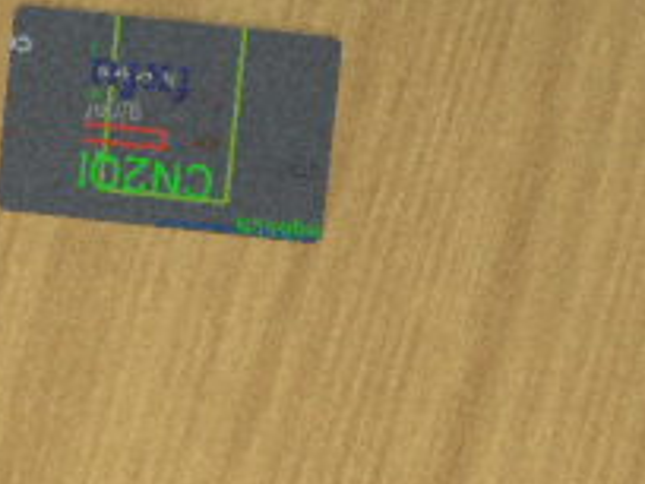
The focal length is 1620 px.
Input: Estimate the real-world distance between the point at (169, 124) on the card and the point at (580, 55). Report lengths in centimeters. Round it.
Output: 11 cm
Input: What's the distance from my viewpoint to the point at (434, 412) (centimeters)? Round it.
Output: 43 cm
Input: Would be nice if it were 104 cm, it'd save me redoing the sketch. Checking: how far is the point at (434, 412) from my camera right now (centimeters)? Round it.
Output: 43 cm
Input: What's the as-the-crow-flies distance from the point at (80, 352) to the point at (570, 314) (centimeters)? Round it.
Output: 13 cm
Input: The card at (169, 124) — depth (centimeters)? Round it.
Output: 42 cm
